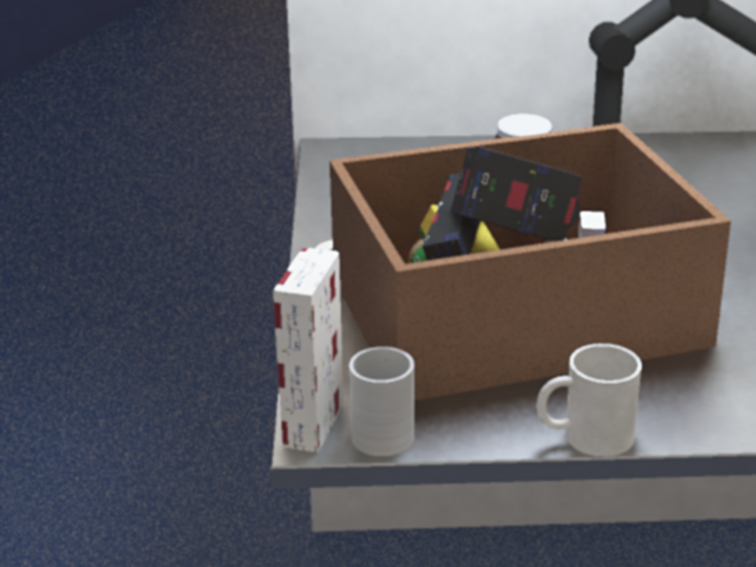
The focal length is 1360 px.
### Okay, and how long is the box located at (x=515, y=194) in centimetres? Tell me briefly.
Somewhere around 13 centimeters.

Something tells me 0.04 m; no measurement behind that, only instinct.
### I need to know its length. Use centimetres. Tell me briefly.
About 13 centimeters.

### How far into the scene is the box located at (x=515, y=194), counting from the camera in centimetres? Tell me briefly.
157 centimeters, roughly.

